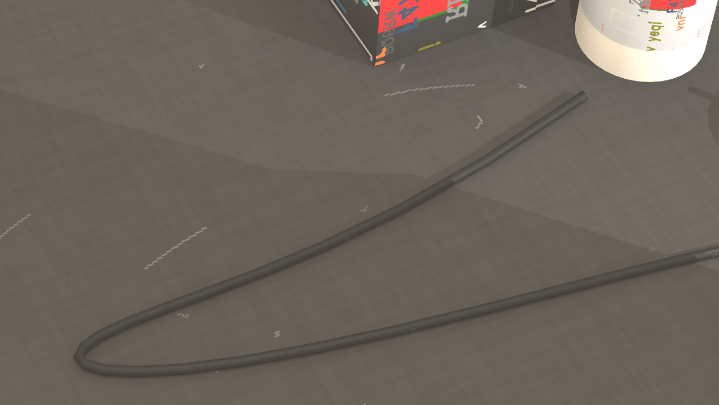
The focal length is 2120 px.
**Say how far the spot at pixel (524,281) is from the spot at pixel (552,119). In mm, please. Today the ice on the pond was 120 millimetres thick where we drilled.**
That's roughly 67 mm.

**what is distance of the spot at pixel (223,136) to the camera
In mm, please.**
About 690 mm.

